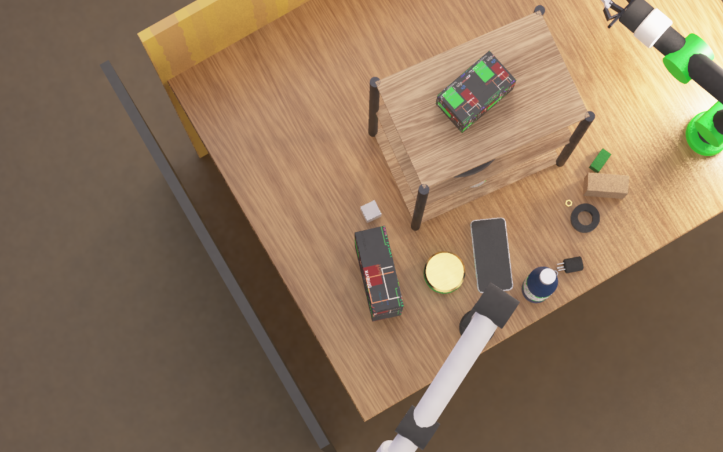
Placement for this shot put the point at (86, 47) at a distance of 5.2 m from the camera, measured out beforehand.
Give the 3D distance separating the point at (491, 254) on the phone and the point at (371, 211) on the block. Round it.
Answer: approx. 0.3 m
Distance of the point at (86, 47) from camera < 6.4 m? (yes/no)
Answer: yes
